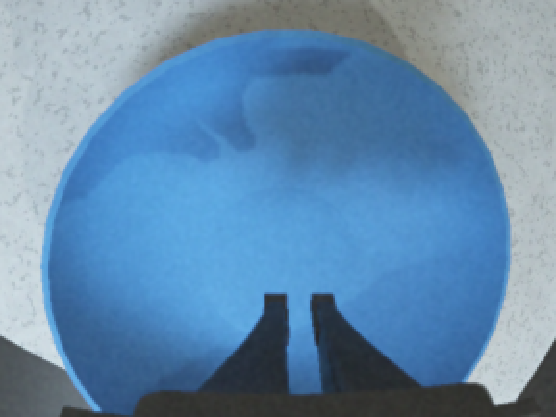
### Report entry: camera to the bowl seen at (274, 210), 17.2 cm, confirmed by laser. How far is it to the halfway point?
8.6 cm

